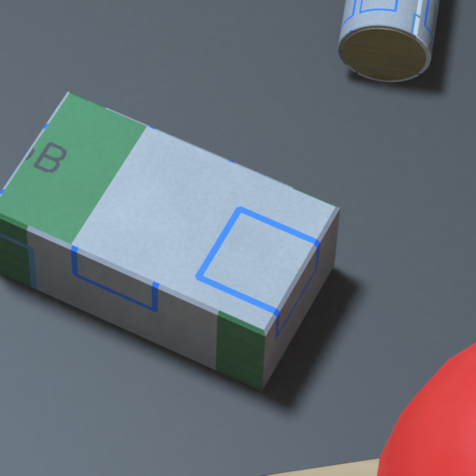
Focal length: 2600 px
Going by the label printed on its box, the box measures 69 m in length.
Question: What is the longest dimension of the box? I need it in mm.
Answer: About 69 mm, going by the photo. Is 69 m a typo?

